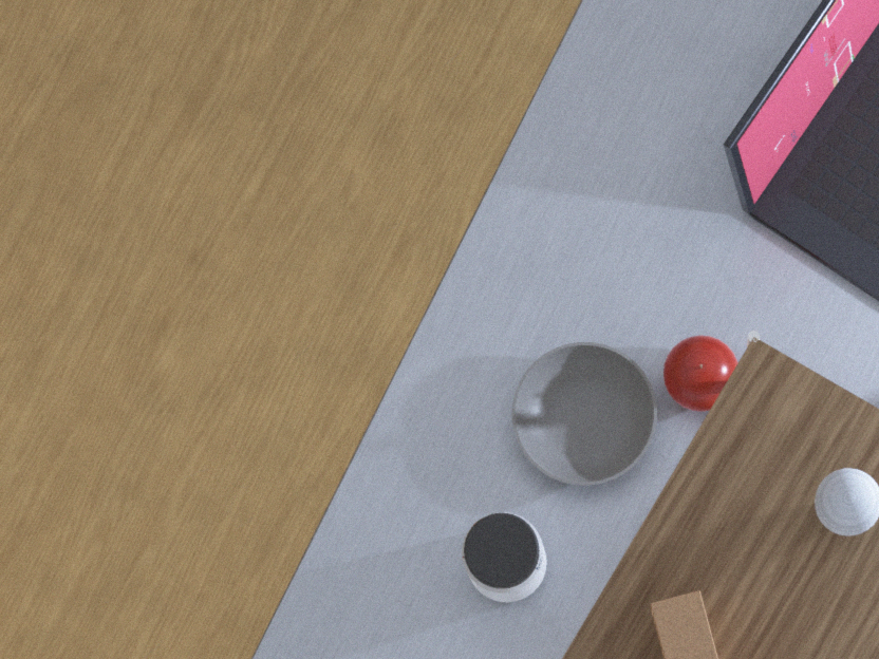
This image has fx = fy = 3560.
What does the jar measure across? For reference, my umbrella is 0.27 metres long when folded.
approximately 0.07 metres
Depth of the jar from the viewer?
approximately 3.21 metres
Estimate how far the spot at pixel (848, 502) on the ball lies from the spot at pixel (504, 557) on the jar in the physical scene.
approximately 0.39 metres
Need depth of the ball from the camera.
approximately 2.97 metres
